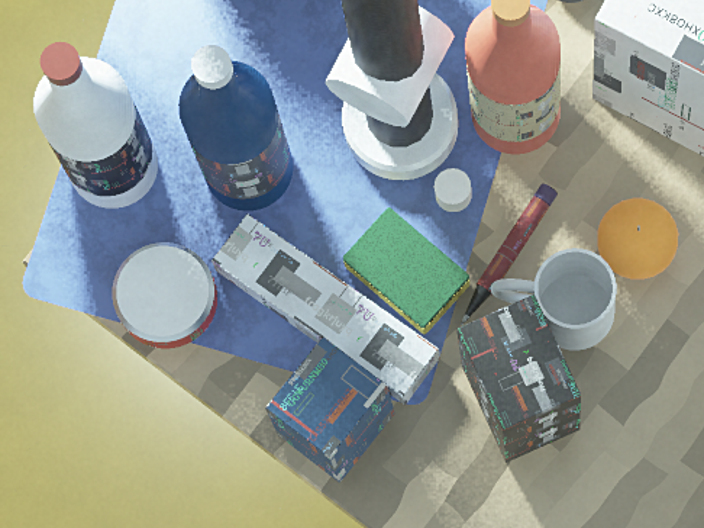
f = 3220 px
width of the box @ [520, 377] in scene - 0.08 metres.
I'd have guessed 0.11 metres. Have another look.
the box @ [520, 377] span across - 0.08 metres.
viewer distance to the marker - 2.7 metres.
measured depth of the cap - 2.7 metres.
